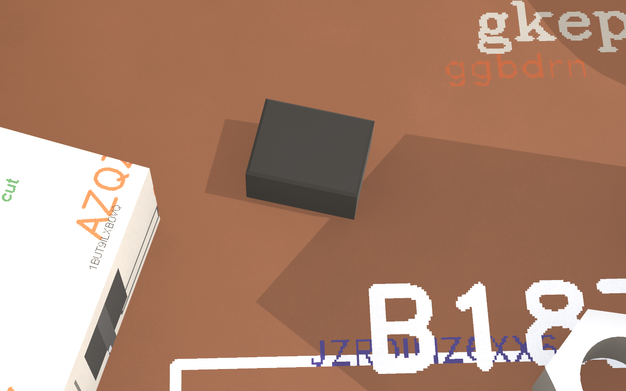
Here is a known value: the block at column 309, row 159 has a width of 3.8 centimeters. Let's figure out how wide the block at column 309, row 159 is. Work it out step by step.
Actual span ≈ 3.8 cm (from the question)
Answer: 3.8 cm
